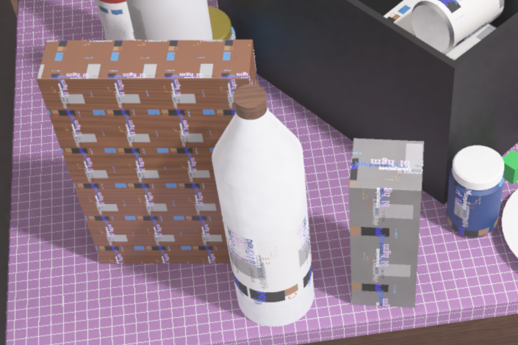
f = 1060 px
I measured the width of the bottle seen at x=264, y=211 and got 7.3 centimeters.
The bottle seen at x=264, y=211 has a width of 7.3 centimeters.
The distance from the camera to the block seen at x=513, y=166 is 112.4 centimeters.
